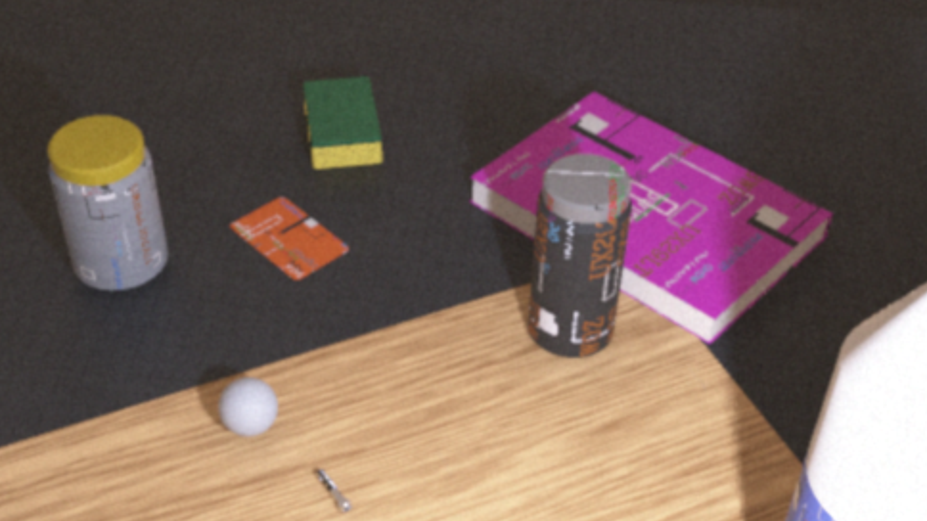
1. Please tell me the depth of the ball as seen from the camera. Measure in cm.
87.1 cm
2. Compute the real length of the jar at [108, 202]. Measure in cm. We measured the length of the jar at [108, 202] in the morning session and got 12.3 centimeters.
12.3 cm
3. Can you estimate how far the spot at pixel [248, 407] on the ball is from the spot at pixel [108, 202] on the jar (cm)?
18.2 cm
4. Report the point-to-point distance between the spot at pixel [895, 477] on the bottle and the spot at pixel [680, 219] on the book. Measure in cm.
41.8 cm
